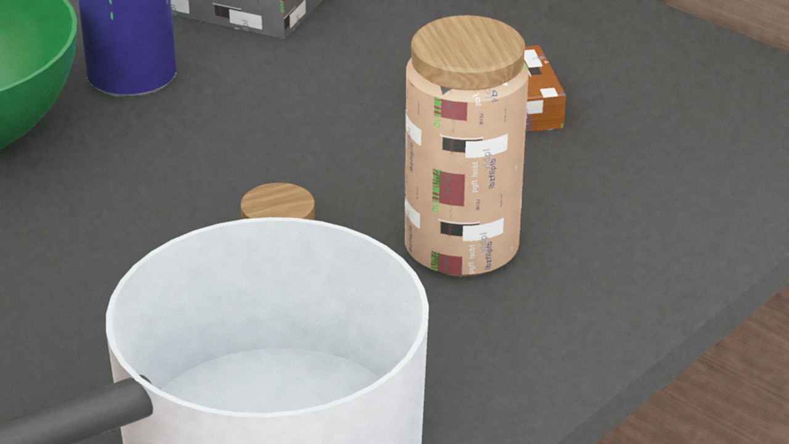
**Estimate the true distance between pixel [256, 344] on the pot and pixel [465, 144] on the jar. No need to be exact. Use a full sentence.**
Measured in 3D, the distance from pixel [256, 344] on the pot to pixel [465, 144] on the jar is 0.17 metres.

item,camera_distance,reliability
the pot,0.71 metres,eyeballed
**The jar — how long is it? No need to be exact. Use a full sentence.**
The true length of the jar, not its pixel size, is 0.16 metres.

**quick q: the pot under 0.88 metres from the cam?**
no

